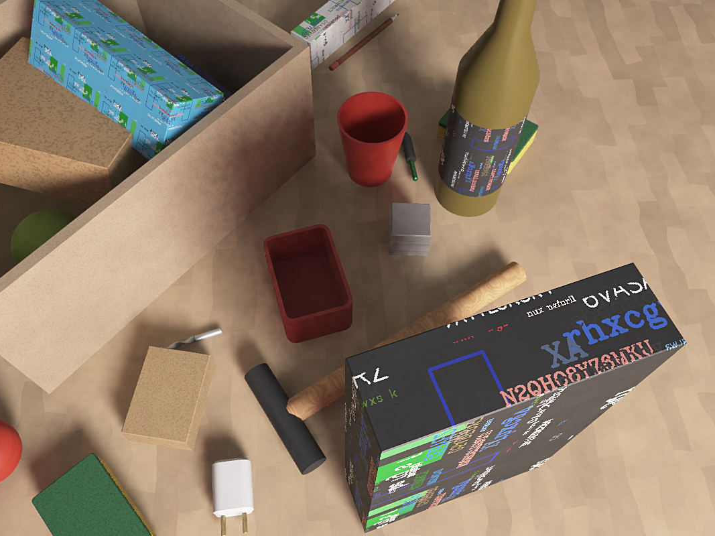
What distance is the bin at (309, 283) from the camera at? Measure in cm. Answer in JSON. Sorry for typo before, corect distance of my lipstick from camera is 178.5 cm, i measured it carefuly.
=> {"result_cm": 70}
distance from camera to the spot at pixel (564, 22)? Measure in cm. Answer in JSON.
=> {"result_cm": 91.2}
